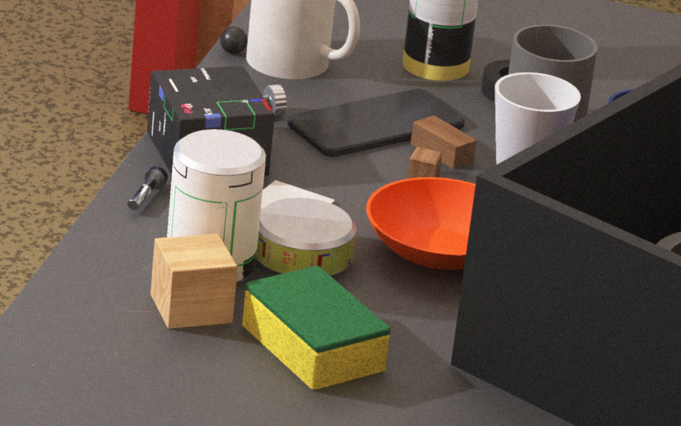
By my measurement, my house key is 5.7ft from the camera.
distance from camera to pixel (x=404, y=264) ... 8ft
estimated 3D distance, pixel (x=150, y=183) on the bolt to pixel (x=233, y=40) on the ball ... 1ft
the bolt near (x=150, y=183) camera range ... 8ft
